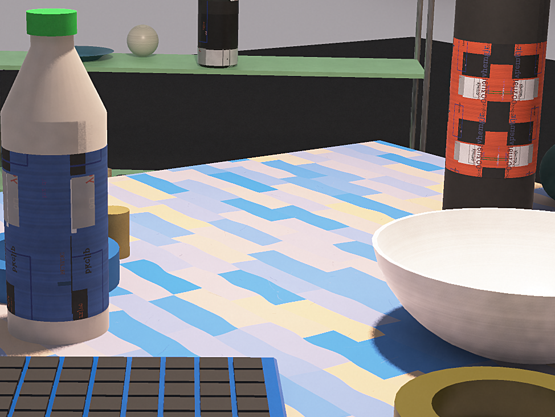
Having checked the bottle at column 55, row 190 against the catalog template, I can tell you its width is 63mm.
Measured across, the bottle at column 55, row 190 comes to 63mm.
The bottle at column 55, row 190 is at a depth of 754mm.
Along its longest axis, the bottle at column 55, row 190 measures 203mm.
